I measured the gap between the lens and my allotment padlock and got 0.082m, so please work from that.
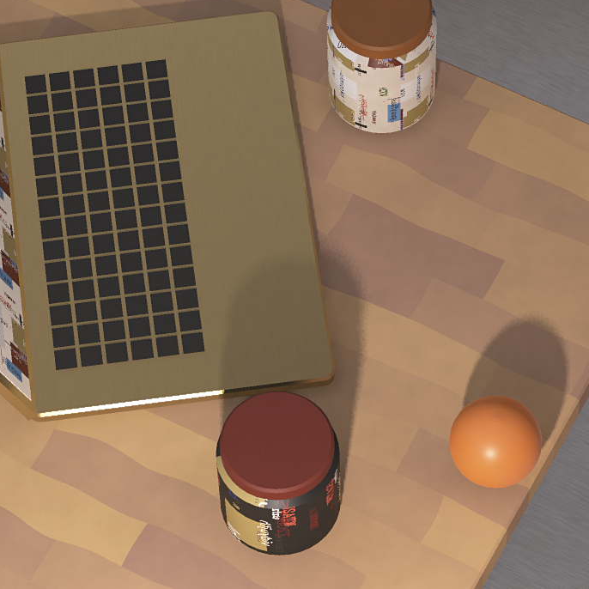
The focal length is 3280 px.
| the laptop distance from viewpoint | 2.5m |
